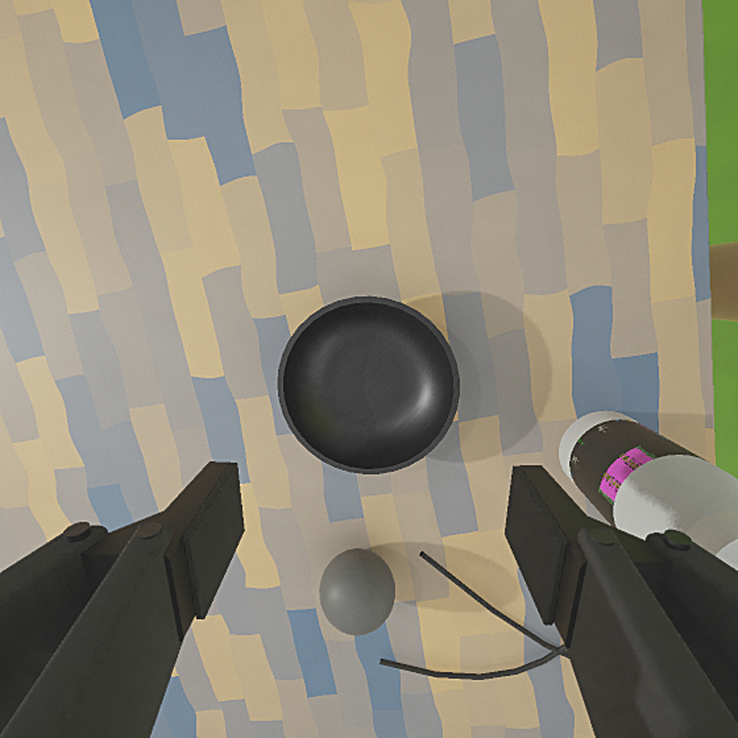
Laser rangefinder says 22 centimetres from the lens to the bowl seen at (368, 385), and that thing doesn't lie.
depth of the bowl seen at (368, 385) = 22 centimetres
